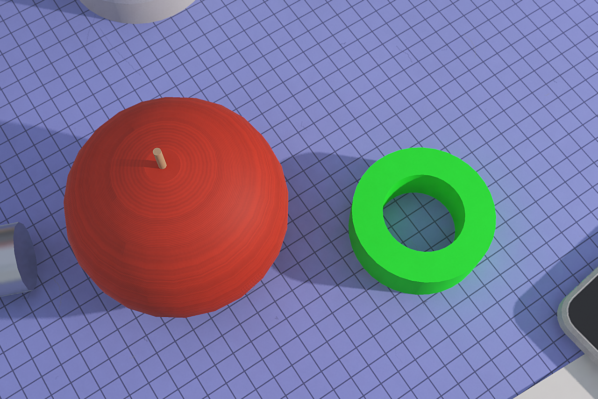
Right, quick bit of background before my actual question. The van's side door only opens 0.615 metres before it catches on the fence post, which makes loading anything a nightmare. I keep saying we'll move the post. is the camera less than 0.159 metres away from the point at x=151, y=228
No
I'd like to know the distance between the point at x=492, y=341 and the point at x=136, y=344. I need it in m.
0.138 metres
